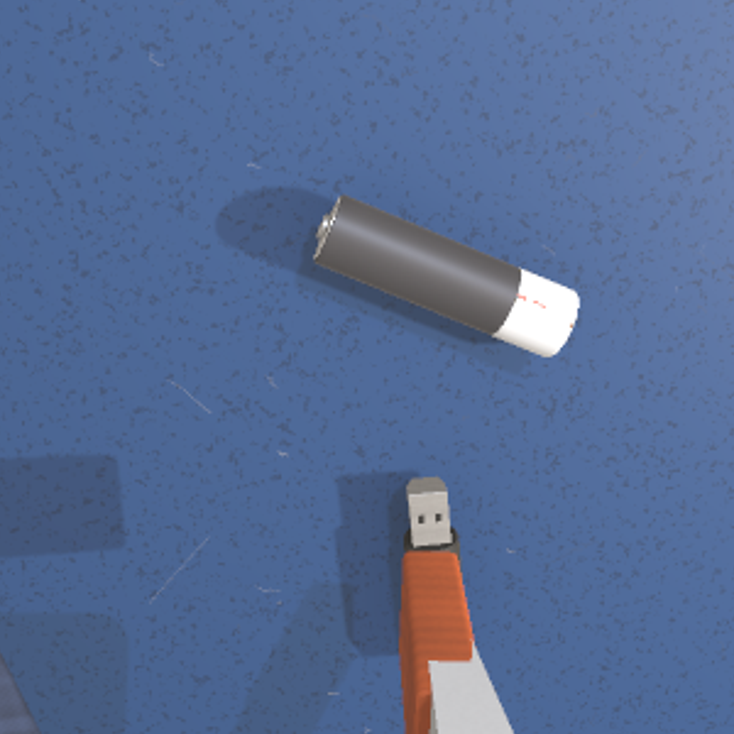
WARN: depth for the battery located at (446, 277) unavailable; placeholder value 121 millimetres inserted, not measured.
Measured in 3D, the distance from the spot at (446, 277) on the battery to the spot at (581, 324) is 36 millimetres.
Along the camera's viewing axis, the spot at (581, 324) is 180 millimetres out.
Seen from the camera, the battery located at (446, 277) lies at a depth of 161 millimetres.
